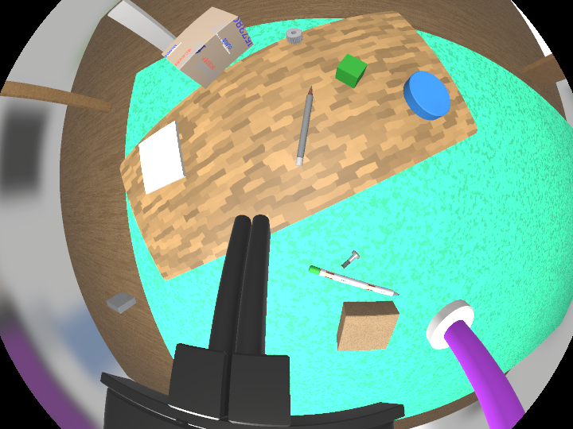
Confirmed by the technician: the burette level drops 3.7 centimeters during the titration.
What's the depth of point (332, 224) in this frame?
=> 21.2 centimeters
